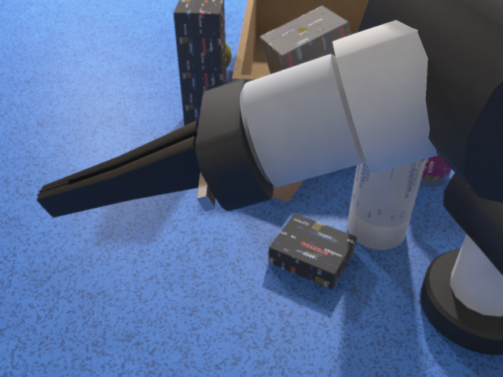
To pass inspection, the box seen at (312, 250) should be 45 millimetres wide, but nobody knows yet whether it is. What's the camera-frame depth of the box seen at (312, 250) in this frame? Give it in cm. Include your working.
Real size ≈ 8.8 cm
Opposite edges: (278, 235), (346, 264)
Apparent size = √((346 - 278)² + (264 - 235)²) = 74 px
Focal length ≈ 530 px
Depth = focal length × real size / apparent size = 530 × 8.8 / 74 = 63.0 cm
